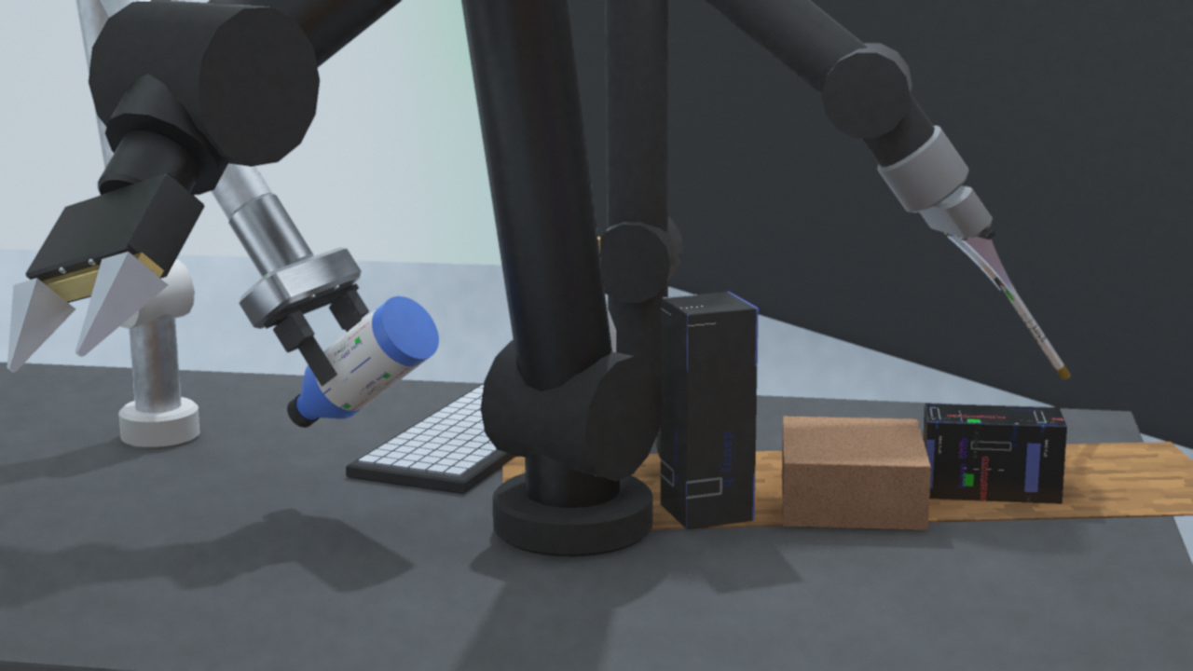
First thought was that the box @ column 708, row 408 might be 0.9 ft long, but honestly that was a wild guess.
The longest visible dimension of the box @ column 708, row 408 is 0.7 ft.
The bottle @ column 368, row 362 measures 0.2 ft across.
